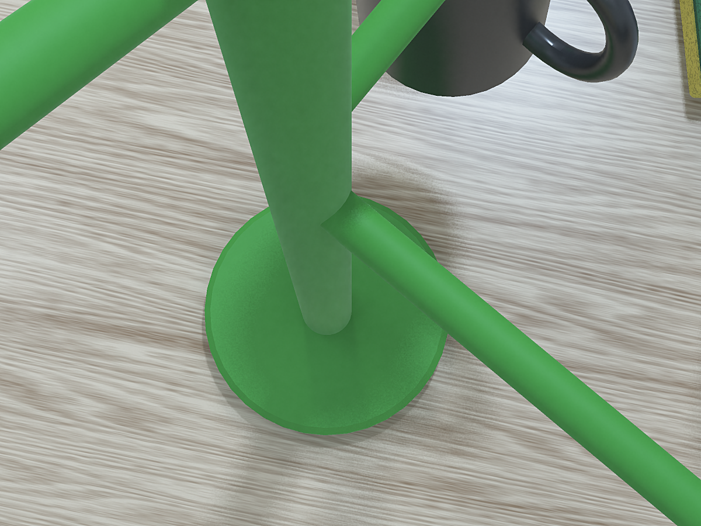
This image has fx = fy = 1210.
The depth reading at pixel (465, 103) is 58.7 cm.
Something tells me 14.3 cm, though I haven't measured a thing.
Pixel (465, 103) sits 58.7 cm from the camera.
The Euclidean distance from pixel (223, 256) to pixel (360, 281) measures 6.5 cm.
